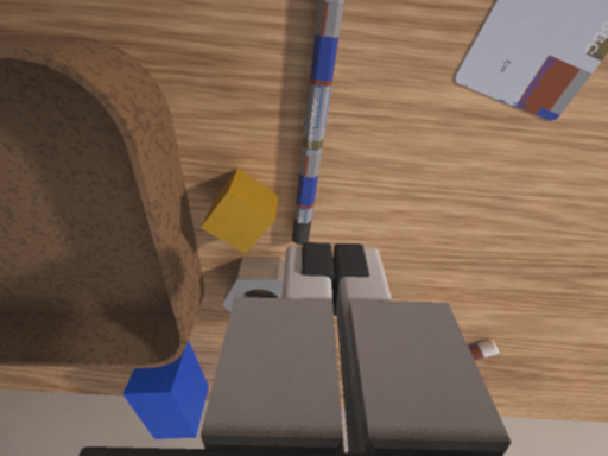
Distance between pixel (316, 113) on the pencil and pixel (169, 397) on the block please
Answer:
19.6 centimetres.
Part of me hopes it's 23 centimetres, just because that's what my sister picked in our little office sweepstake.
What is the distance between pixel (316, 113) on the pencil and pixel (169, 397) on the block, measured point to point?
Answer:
19.6 centimetres.
